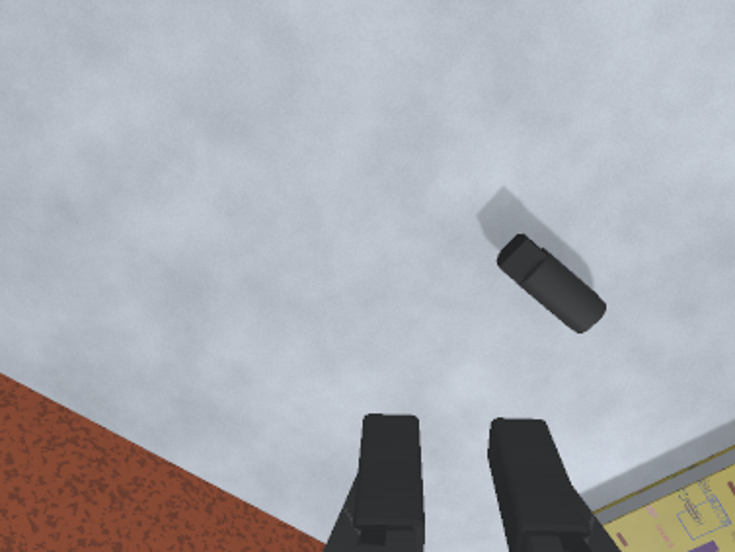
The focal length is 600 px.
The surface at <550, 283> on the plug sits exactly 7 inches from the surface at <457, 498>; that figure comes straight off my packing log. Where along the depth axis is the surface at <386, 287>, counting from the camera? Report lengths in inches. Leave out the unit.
14.4

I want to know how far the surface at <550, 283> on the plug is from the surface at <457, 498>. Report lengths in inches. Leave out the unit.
7

